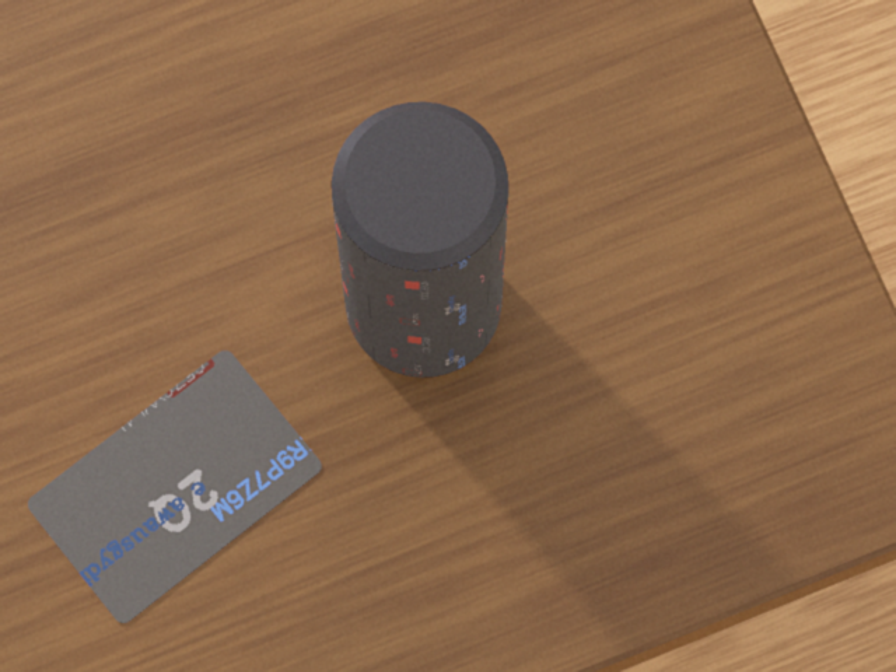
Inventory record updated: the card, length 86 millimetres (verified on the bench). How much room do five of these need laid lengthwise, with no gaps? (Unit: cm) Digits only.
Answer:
43
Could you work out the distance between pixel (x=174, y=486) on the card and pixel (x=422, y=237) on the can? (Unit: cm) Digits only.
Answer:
16.4
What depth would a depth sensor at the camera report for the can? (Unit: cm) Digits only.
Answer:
86.4
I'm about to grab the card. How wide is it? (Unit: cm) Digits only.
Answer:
5.3
